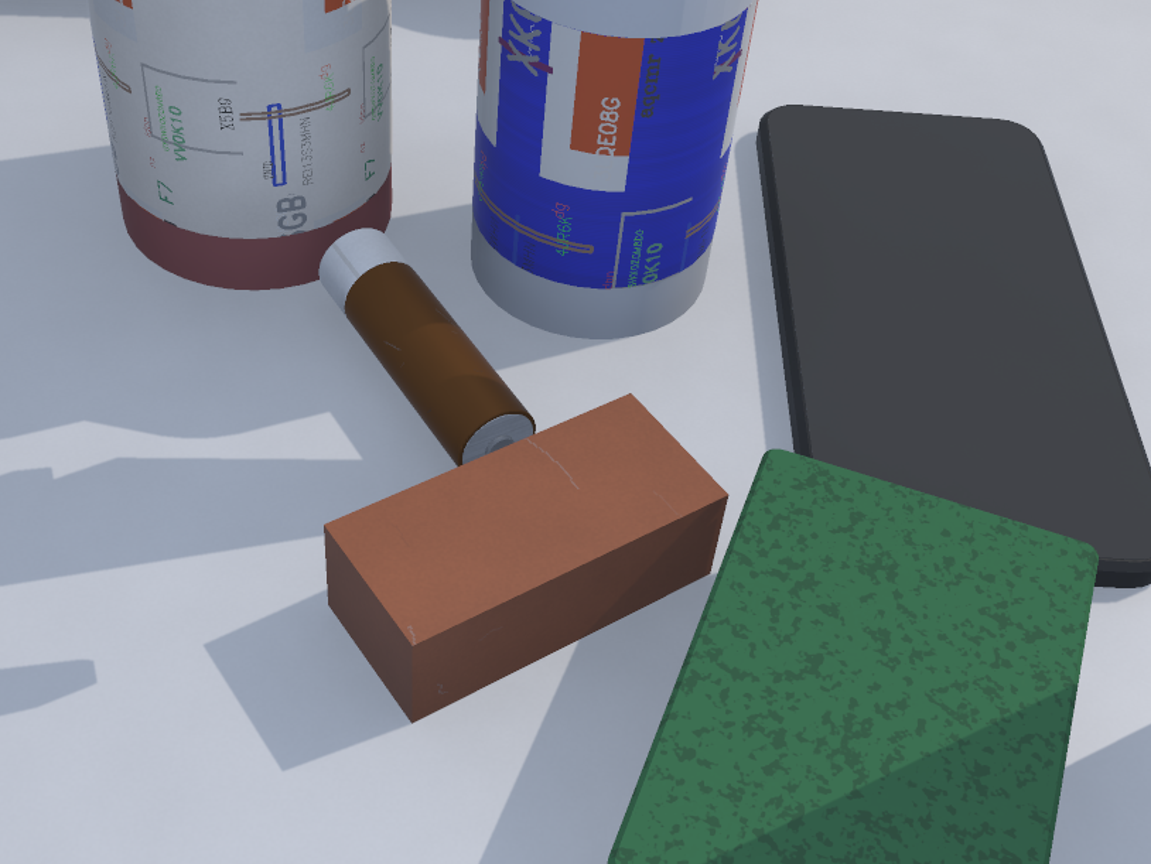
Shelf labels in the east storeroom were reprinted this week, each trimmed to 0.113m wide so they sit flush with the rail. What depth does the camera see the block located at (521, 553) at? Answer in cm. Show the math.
True span ≈ 3.9 cm
Opposite edges: (481, 456), (574, 641)
Span in pixels = √((574 − 481)² + (641 − 456)²) = 207 px
Focal length ≈ 1550 px
Distance = focal length × true span / span in pixels = 1550 × 3.9 / 207 = 29.2 cm
